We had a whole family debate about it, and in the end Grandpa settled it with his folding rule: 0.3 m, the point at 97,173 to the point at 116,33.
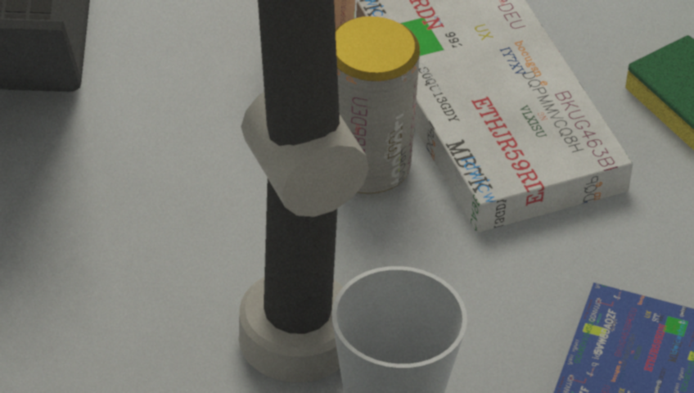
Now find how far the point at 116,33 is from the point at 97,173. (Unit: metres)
0.3 m
